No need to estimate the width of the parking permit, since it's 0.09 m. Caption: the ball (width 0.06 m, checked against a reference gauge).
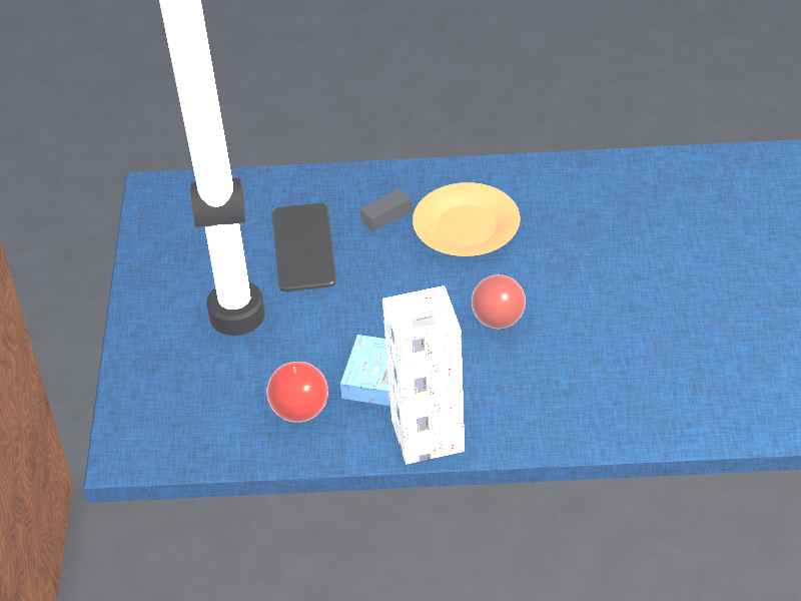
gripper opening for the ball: 0.06 m
